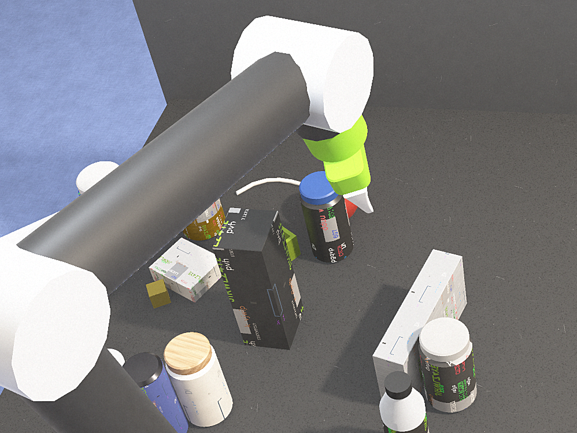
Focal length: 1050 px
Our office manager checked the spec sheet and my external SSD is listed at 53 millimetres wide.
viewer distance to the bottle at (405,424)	1178 millimetres
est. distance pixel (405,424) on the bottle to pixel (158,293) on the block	471 millimetres
